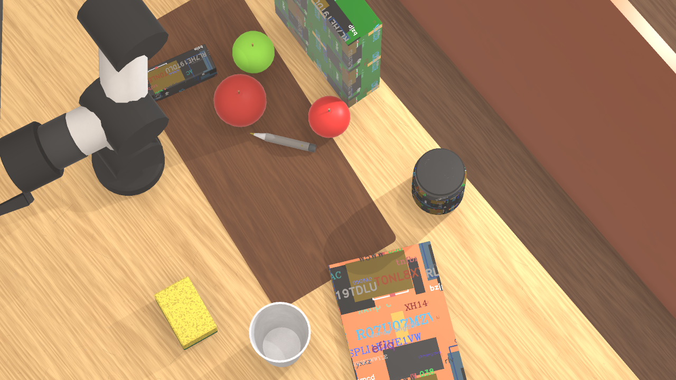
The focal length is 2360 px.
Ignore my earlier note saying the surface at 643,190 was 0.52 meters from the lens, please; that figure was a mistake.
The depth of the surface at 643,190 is 3.97 meters.
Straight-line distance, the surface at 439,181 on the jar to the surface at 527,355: 0.29 meters.
